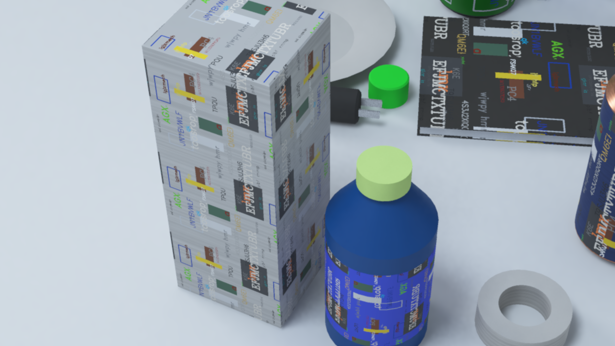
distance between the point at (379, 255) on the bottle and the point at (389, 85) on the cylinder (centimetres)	25
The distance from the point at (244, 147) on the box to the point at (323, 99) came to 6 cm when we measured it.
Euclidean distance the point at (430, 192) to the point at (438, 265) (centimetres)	6
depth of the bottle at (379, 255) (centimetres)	55
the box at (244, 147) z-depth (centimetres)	54
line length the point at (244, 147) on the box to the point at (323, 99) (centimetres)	6
